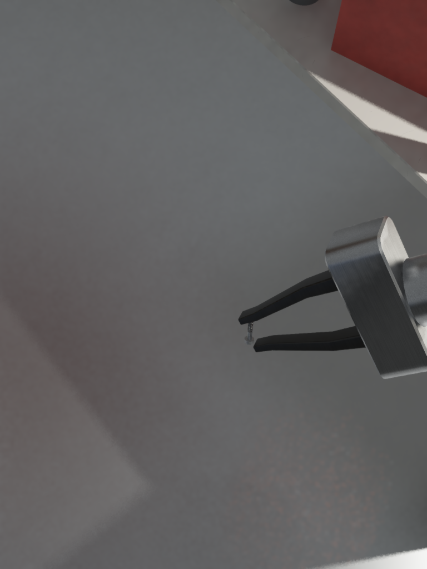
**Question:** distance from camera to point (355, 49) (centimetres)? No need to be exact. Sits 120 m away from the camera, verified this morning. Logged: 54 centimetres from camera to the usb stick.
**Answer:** I think there's been a mix-up: it looks like 115 centimetres, not 120 m.

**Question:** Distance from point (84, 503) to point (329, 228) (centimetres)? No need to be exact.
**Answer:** 79 centimetres.

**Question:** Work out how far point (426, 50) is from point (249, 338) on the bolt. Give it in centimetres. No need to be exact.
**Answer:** 53 centimetres.

